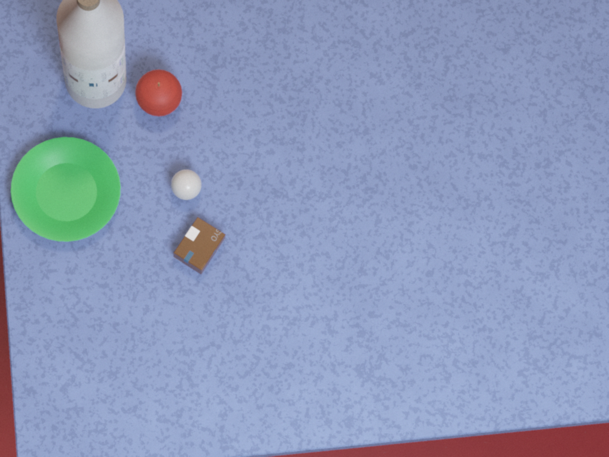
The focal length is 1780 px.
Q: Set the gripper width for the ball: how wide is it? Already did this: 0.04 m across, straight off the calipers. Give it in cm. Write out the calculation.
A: Actual size ≈ 4.0 cm (as stated)
So the width is 4.0 cm.
